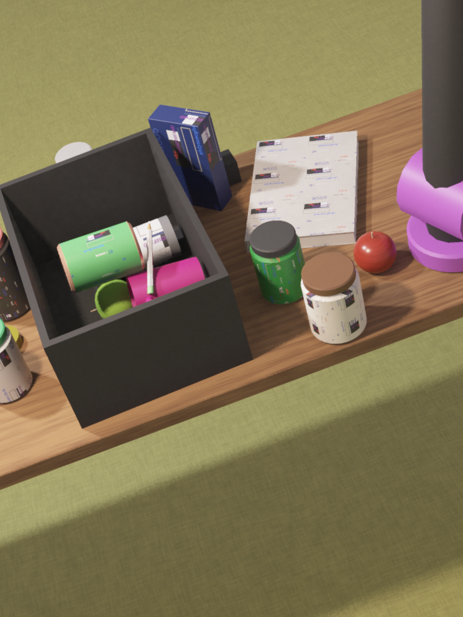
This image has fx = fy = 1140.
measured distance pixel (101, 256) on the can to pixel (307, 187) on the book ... 0.39 metres
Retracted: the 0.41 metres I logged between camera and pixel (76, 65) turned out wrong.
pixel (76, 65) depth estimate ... 3.64 metres
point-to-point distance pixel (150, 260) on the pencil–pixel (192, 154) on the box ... 0.25 metres
